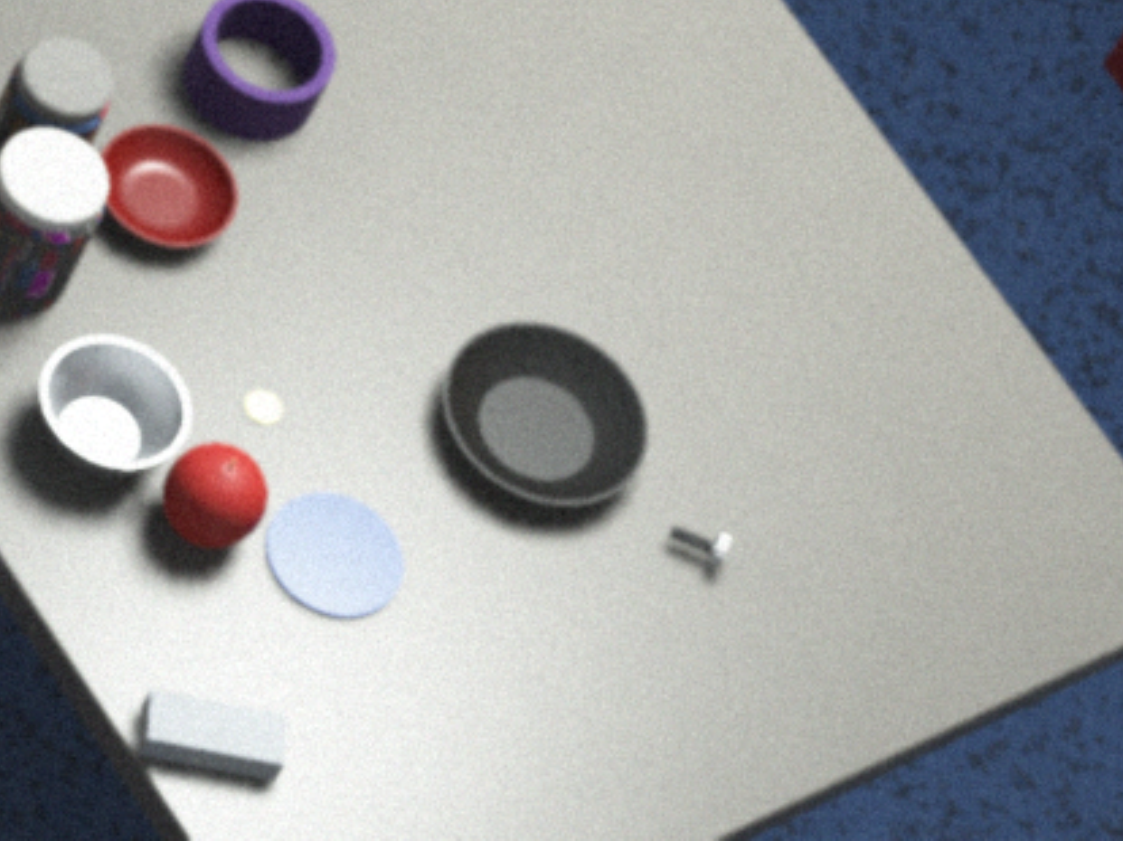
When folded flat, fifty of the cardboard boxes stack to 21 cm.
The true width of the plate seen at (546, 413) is 14 cm.
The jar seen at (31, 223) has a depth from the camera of 487 cm.
